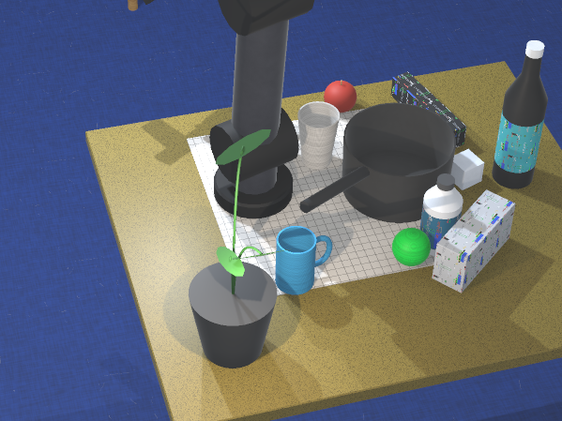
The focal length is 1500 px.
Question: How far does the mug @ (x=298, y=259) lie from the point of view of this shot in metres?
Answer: 2.48 m.

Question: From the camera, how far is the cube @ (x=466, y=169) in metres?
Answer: 2.72 m.

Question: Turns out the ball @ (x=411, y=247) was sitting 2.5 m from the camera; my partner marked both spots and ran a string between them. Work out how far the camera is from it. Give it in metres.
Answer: 2.5 m.

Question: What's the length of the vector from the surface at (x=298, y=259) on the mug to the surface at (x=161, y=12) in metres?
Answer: 1.96 m.

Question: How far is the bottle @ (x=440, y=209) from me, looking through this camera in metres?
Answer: 2.49 m.

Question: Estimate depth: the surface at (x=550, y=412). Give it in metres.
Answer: 3.25 m.

